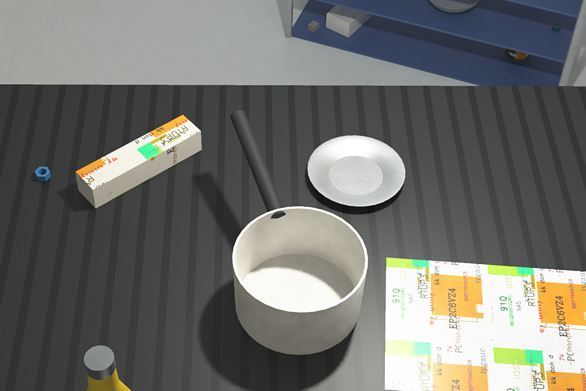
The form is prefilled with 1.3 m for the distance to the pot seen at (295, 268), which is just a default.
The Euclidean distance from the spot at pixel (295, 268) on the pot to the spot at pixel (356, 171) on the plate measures 0.2 m.
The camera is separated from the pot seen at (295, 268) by 1.4 m.
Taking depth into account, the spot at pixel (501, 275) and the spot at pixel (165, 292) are 0.5 m apart.
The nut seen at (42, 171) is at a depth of 1.5 m.
